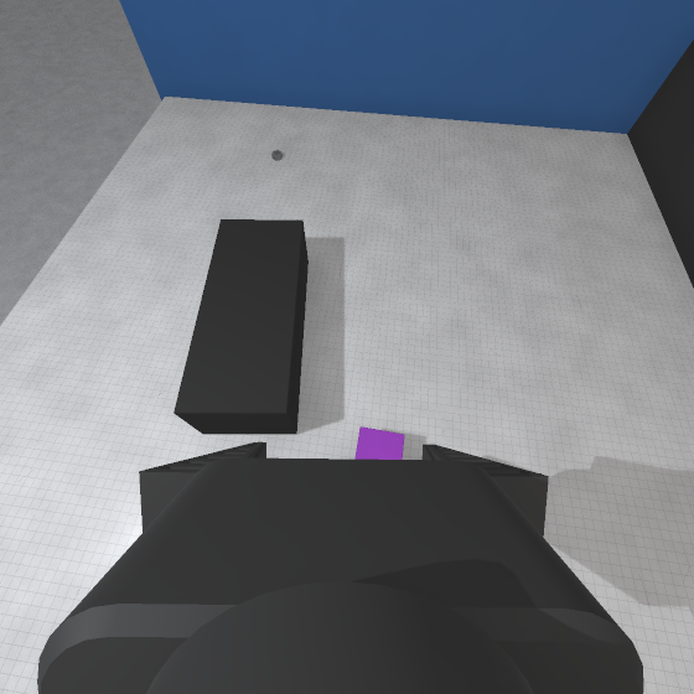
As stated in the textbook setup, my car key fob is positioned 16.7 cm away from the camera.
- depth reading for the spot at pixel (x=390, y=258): 49.3 cm
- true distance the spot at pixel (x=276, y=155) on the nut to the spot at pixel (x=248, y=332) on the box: 39.6 cm
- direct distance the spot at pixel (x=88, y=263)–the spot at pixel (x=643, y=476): 72.1 cm
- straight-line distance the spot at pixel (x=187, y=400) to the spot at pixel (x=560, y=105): 77 cm
